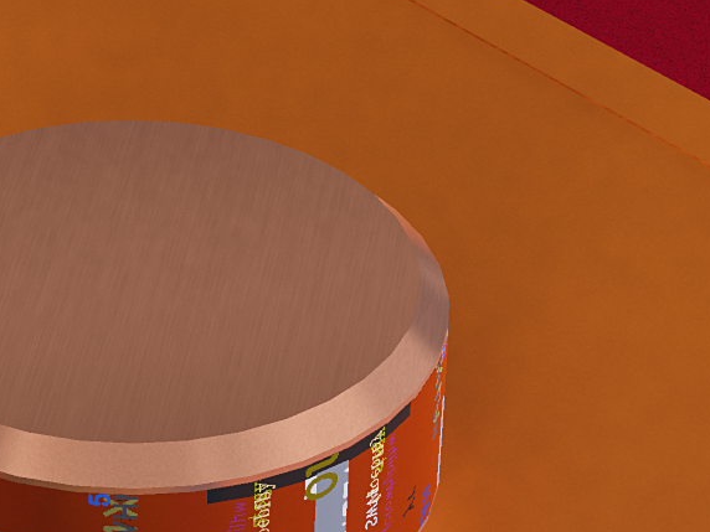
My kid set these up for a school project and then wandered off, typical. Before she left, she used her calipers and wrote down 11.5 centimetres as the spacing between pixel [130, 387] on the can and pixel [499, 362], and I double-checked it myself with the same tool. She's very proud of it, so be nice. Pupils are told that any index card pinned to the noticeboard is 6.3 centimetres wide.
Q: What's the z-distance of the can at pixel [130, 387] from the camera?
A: ~60.8 centimetres.
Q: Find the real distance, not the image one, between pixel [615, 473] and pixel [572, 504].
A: ~1.3 centimetres.
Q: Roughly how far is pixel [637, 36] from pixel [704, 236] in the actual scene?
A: ~303.8 centimetres.
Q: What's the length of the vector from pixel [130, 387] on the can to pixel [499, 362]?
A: 11.5 centimetres.
